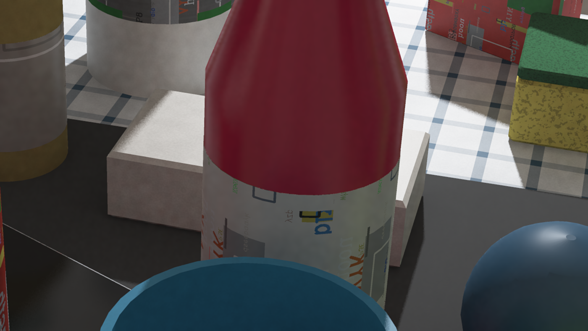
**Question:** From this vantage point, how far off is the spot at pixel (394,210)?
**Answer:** roughly 43.7 cm

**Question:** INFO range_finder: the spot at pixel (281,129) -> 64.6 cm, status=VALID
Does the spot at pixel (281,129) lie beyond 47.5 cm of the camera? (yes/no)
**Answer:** yes

